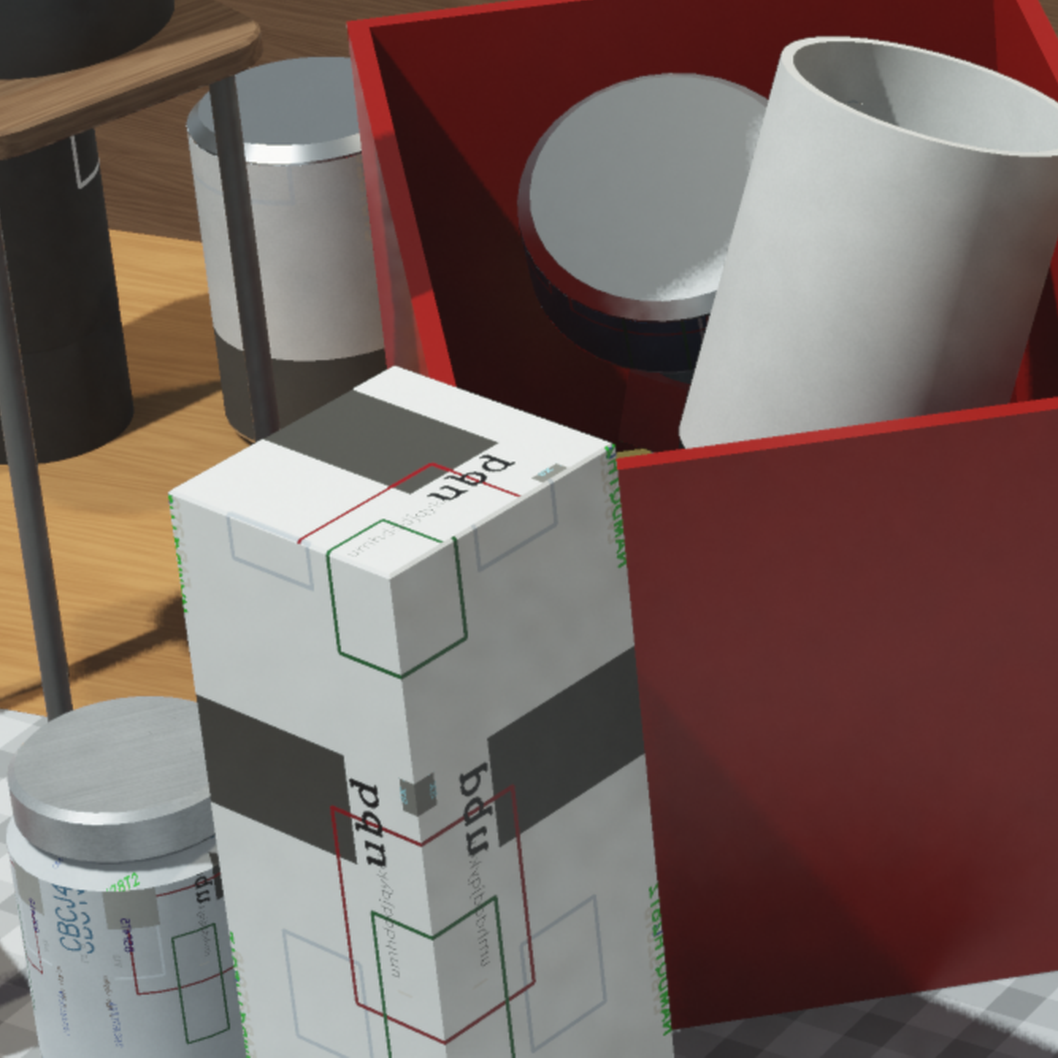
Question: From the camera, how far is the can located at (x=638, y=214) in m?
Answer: 1.58 meters

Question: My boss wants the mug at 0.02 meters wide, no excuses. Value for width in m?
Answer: 0.08 meters

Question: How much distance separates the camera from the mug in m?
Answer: 1.45 meters

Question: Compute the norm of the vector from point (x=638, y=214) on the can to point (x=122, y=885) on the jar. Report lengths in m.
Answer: 0.27 meters

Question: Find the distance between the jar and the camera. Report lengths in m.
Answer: 1.4 meters

